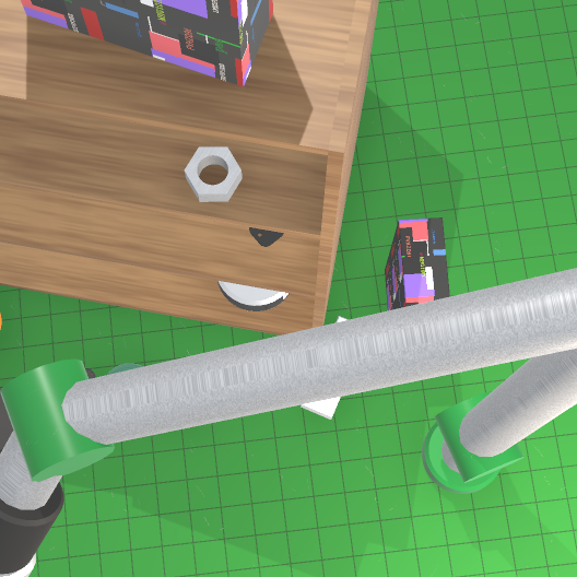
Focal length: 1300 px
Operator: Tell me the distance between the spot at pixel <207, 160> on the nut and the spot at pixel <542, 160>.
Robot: around 0.55 m
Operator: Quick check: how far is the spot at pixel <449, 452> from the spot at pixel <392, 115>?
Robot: around 0.398 m
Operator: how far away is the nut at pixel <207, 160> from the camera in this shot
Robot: around 1.015 m
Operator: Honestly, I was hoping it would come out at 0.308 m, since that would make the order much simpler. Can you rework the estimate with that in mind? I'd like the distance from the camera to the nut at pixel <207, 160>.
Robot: around 1.015 m
